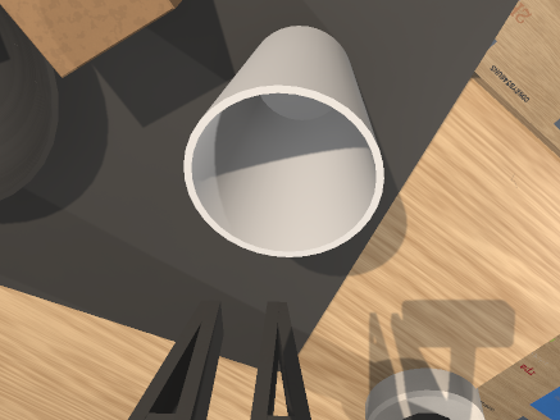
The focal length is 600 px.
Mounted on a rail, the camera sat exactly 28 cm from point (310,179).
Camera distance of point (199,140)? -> ~22.5 cm
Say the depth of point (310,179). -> 28 cm
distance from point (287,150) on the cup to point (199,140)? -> ~8.2 cm
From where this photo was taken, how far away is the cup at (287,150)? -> ~30 cm
